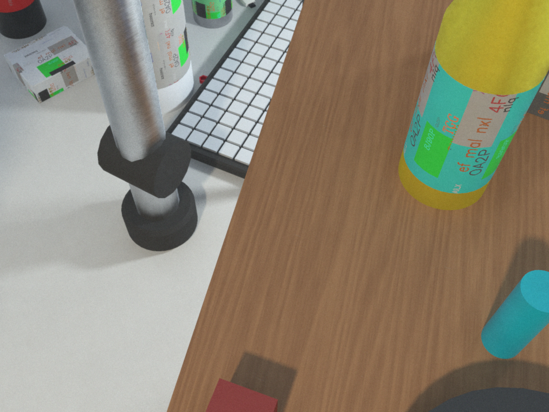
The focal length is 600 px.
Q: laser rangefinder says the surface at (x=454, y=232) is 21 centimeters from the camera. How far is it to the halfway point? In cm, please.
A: 10.5 cm.
